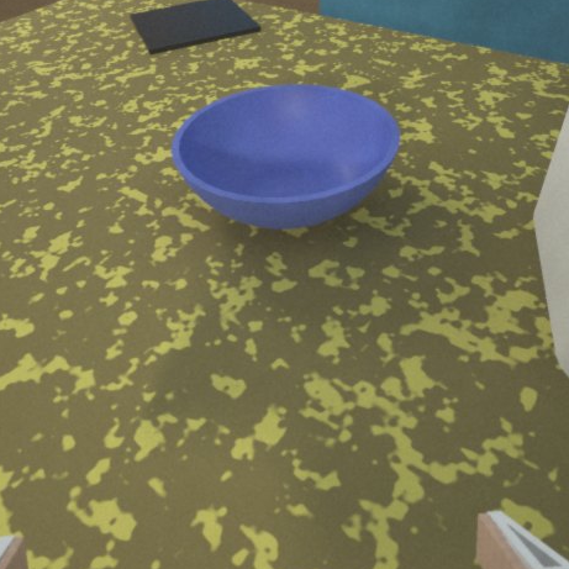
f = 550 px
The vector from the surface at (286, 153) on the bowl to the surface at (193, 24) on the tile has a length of 0.197 metres.
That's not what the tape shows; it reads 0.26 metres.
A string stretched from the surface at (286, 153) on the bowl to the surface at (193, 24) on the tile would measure 0.26 metres.
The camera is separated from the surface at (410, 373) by 0.223 metres.
